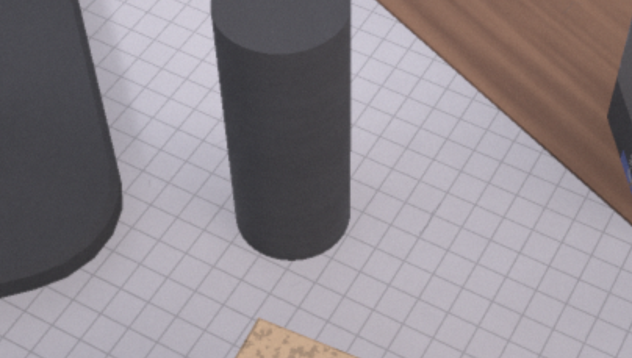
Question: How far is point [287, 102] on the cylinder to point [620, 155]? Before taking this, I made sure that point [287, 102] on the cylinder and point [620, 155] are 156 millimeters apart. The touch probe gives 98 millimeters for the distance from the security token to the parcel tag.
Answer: 156 millimeters

